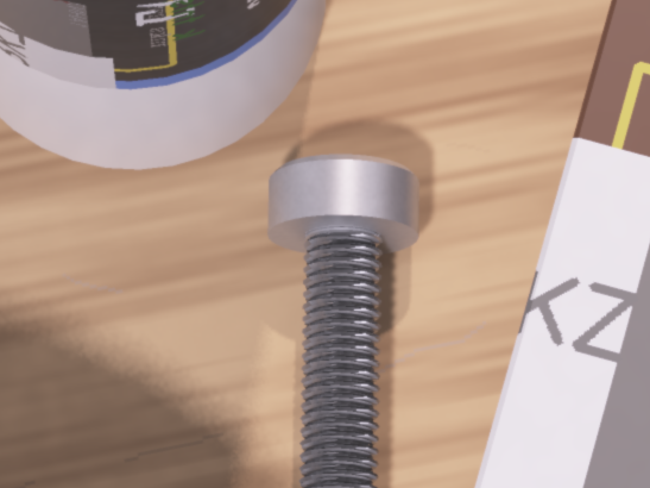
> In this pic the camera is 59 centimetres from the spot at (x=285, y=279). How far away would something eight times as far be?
472 centimetres
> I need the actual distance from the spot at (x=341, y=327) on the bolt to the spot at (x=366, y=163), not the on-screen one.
~2 centimetres
